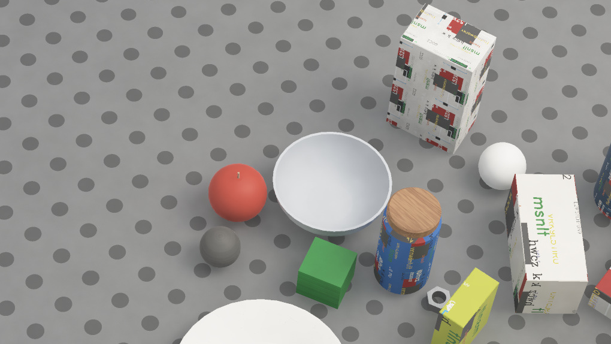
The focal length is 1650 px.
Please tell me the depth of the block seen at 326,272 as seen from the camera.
185 centimeters.

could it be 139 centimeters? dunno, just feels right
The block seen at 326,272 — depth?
185 centimeters.

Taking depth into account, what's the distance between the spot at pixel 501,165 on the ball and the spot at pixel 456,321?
25 centimeters.

